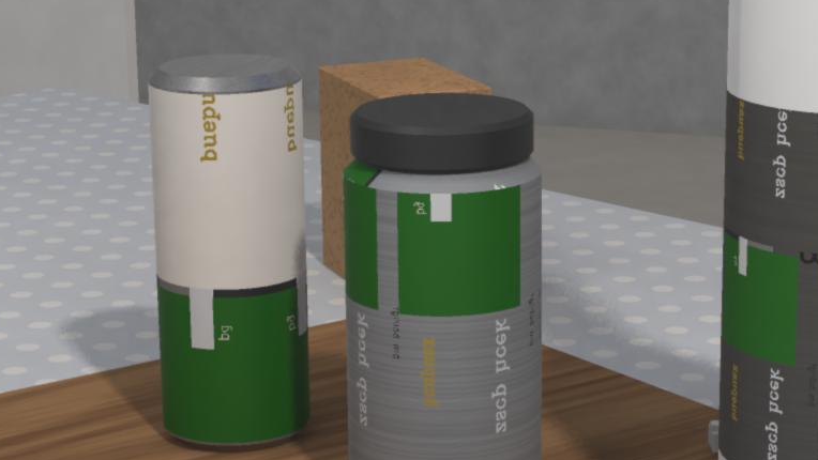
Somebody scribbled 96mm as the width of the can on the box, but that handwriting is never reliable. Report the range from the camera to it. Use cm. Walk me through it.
Real size ≈ 5.3 cm
Endpoints: (155, 255), (306, 250)
Apparent size = √((306 - 155)² + (255 - 250)²) = 151 px
Focal length ≈ 2390 px
Depth = focal length · real size / apparent size = 2390 · 5.3 / 151 = 83.9 cm
